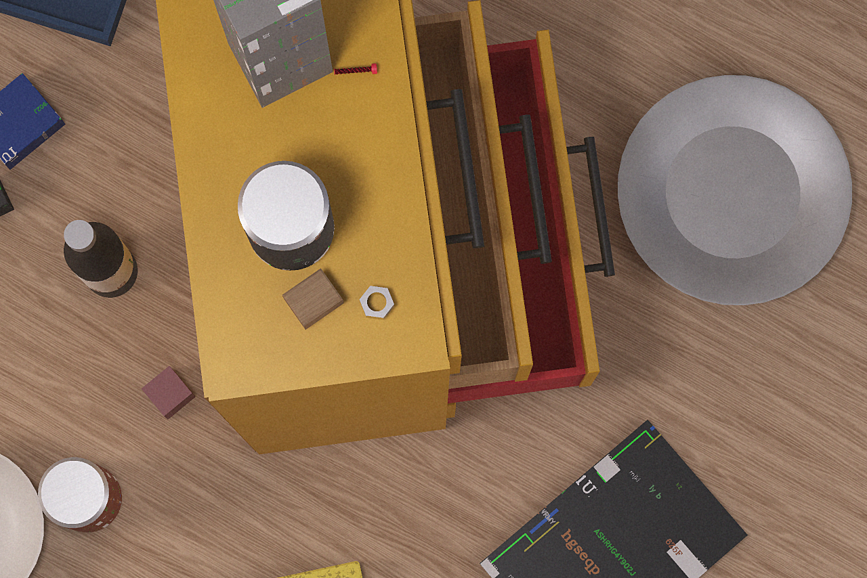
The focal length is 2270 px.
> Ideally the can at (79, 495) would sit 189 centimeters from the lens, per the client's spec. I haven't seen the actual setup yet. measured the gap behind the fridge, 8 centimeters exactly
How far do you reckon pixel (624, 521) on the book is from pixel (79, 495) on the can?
It's about 58 centimeters.
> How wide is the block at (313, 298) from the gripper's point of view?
Approximately 4 centimeters.
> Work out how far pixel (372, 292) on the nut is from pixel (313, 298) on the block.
About 5 centimeters.
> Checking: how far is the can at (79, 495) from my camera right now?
The can at (79, 495) sits about 236 centimeters away.
